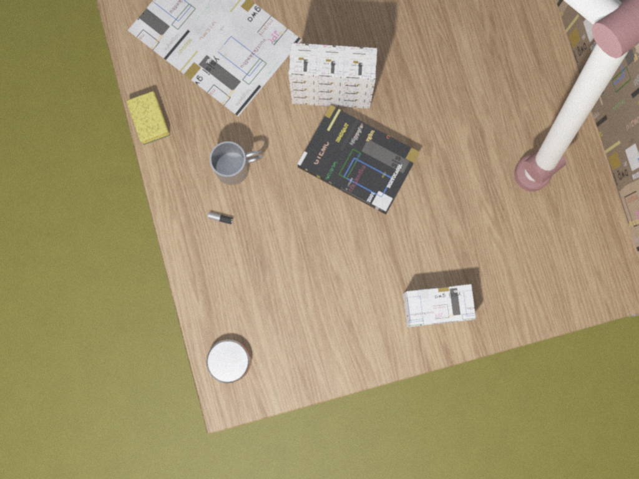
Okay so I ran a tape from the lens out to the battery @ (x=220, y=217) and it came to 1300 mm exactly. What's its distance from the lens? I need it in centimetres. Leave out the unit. 130
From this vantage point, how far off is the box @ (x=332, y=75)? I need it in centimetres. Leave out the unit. 118.5
